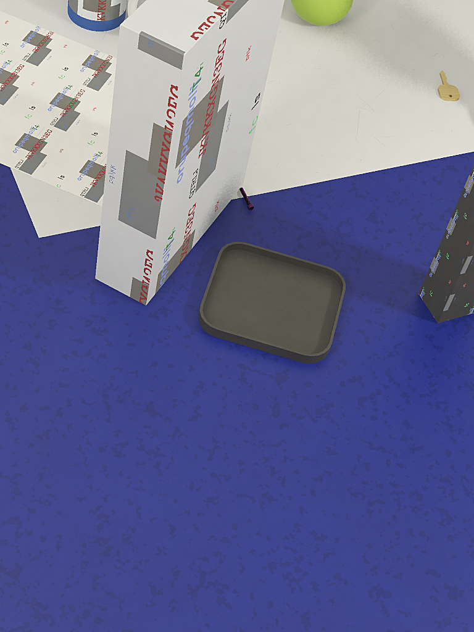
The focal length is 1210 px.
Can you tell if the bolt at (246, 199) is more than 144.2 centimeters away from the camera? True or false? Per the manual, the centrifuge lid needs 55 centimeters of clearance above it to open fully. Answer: false
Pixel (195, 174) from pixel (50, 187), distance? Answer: approximately 20 centimeters
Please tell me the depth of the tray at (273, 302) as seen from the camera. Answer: approximately 116.4 centimeters
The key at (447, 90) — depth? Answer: approximately 140.2 centimeters
